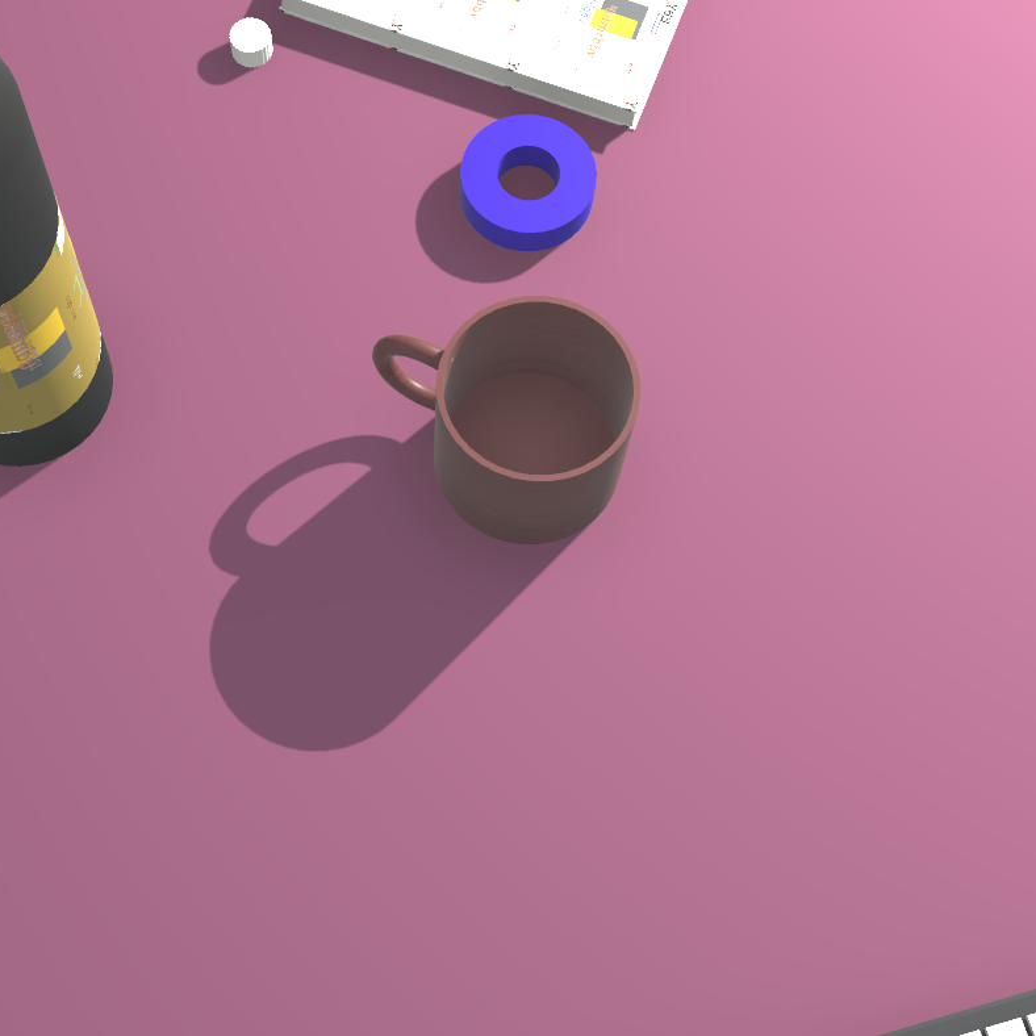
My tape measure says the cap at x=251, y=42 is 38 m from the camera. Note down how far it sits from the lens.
Roughly 38.5in. The 38 m figure must have the wrong number or unit.
